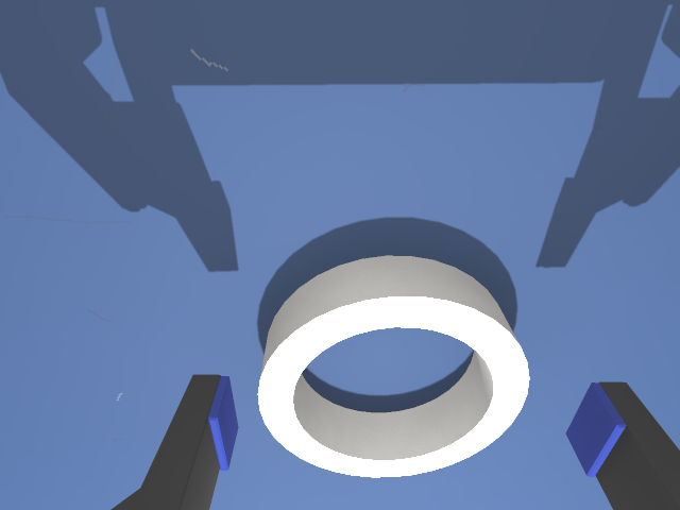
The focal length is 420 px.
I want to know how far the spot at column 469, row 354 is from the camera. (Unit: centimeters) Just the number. 18.1
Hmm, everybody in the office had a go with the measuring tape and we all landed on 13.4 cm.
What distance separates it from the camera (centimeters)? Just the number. 13.4
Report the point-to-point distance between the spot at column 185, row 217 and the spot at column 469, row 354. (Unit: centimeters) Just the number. 9.4
